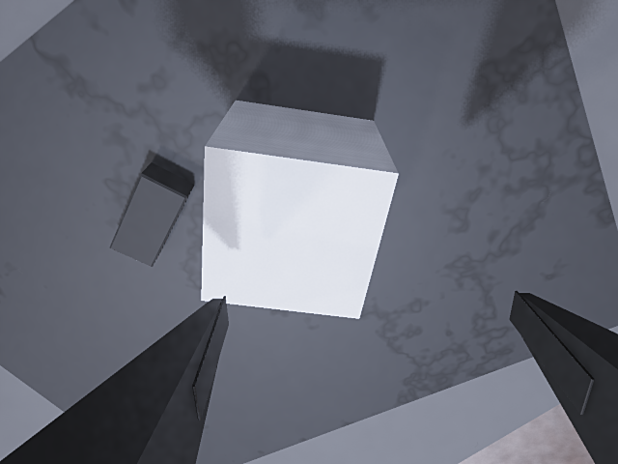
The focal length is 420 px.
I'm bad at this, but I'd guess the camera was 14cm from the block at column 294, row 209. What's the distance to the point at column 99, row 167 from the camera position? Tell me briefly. The distance from the camera to the point at column 99, row 167 is 17.8cm.
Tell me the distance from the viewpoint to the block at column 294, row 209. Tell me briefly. In camera coordinates, the block at column 294, row 209 has a depth of 12.6cm.
